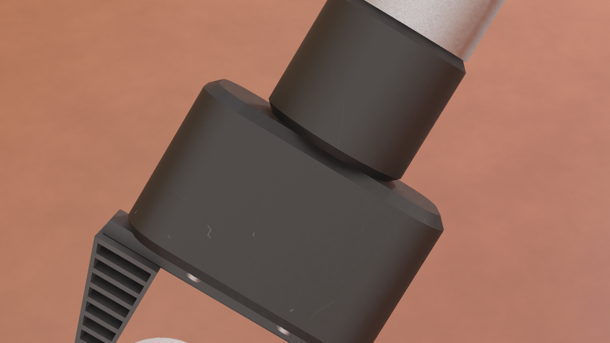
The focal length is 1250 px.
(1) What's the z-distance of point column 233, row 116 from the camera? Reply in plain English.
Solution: Point column 233, row 116 has a depth from the camera of 0.39 metres.
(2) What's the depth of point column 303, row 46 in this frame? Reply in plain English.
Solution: Point column 303, row 46 has a depth from the camera of 0.403 metres.
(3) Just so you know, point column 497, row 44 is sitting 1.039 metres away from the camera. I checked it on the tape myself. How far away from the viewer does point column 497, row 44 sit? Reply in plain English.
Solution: Point column 497, row 44 has a depth from the camera of 1.039 metres.
